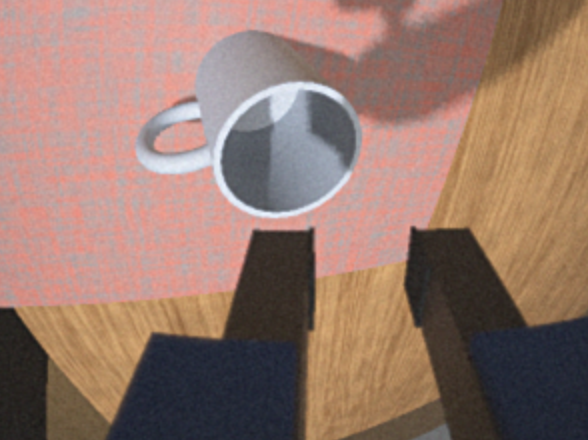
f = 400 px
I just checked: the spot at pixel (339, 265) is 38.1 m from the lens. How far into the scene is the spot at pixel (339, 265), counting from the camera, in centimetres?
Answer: I think there's been a mix-up: it looks like 38.1cm, not 38.1 m.
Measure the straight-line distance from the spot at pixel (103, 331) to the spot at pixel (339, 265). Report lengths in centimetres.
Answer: 23.6cm
